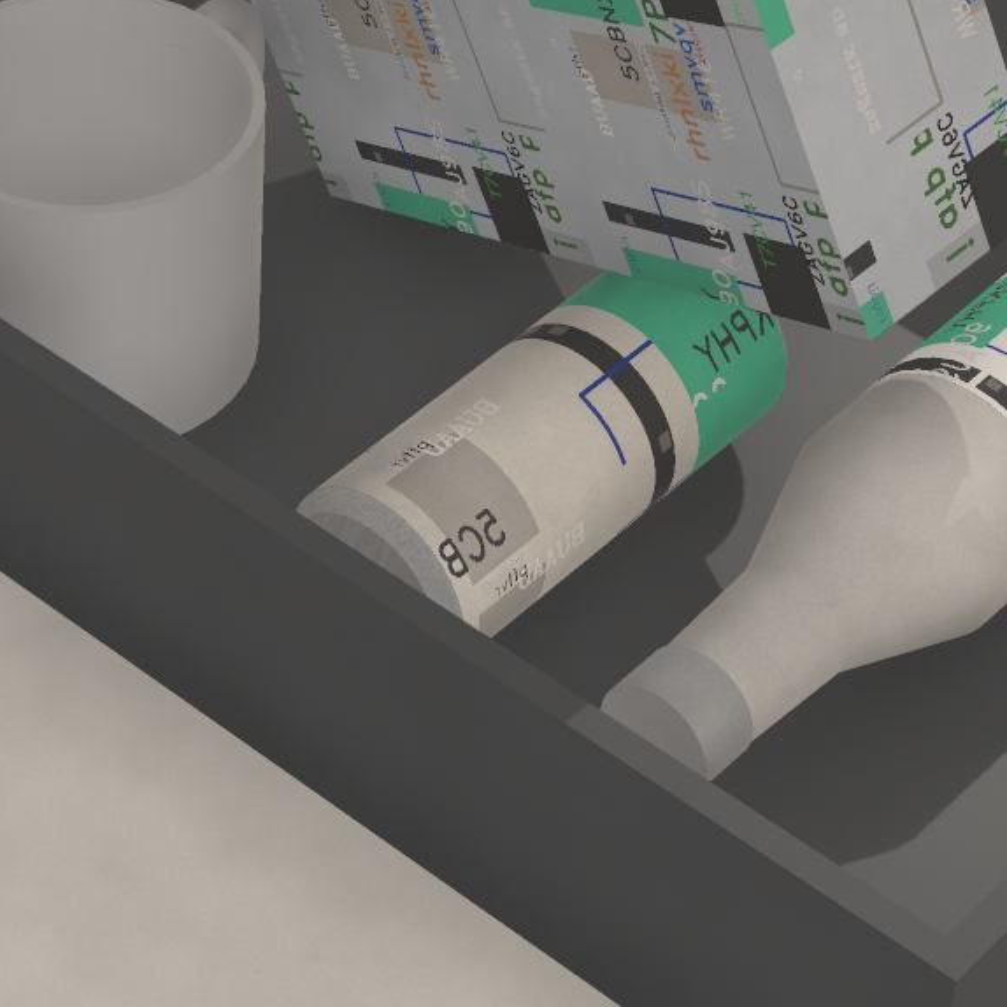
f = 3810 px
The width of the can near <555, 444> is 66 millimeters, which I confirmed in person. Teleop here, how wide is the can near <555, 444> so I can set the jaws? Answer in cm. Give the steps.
Actual size ~ 6.6 cm (given)
Answer: 6.6 cm
